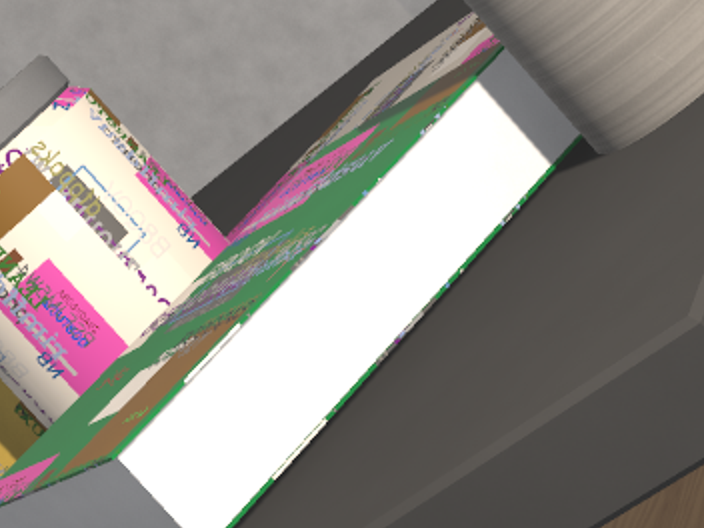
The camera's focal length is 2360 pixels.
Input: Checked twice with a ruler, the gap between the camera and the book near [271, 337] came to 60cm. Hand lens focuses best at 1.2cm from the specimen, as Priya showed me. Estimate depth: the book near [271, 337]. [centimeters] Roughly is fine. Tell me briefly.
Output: Depth: 60cm.
